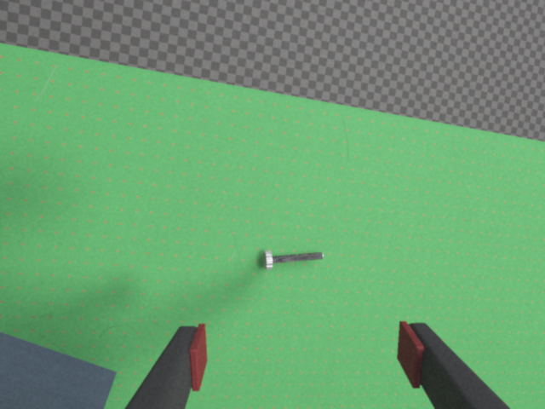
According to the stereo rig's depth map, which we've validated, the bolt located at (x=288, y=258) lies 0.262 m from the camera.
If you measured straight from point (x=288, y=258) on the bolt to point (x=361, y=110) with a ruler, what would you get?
Measured point to point, point (x=288, y=258) on the bolt and point (x=361, y=110) are 0.122 m apart.
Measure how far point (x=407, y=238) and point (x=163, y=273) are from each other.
Going straight from point (x=407, y=238) to point (x=163, y=273) covers 0.187 m.
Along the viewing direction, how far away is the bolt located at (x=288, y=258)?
The bolt located at (x=288, y=258) sits 0.262 m from the camera.
